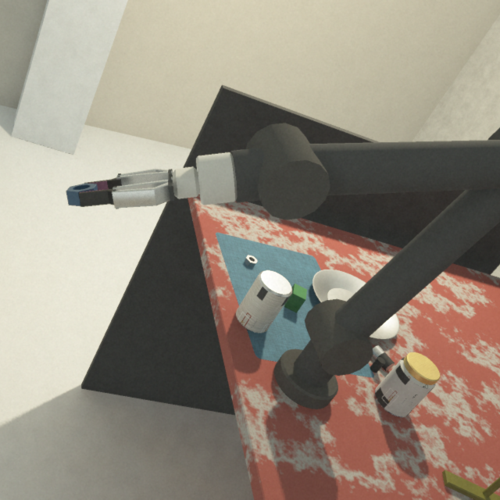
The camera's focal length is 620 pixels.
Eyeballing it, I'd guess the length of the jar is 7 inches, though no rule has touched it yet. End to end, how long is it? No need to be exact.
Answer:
5 inches.
